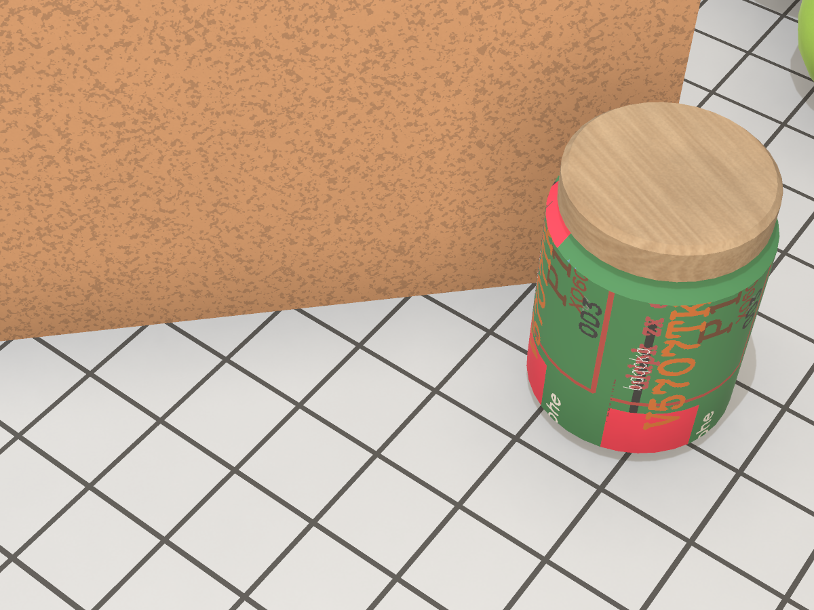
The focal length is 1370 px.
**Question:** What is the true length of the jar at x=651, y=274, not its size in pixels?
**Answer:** Looks like 113 millimetres.

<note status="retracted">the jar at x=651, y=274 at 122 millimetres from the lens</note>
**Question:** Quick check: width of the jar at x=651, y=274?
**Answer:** About 68 millimetres across.

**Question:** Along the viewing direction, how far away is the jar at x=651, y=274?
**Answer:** The depth is 390 millimetres.

